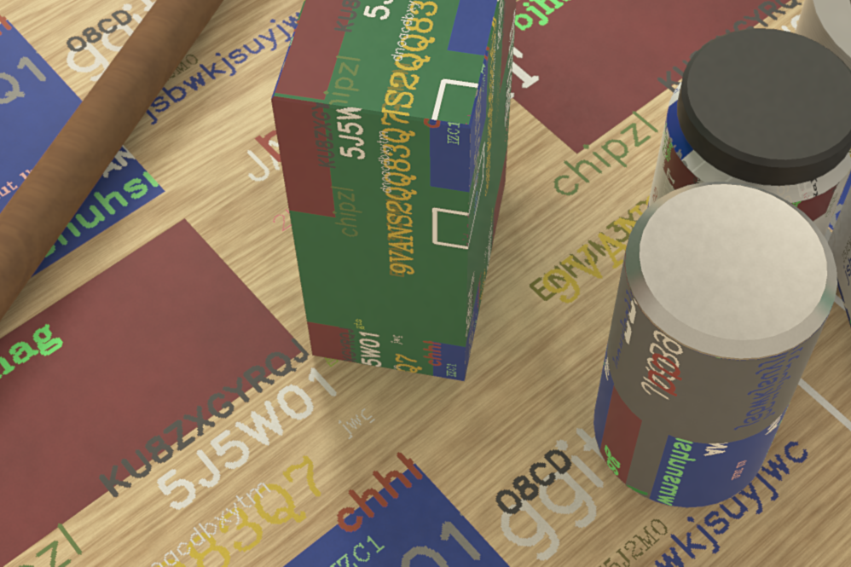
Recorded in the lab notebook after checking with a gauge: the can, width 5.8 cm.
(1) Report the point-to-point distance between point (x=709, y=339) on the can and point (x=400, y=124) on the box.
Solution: 10.4 cm
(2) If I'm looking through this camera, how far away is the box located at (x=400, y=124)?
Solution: 38.6 cm
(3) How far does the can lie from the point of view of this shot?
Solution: 38.5 cm
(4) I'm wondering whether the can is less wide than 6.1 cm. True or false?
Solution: true
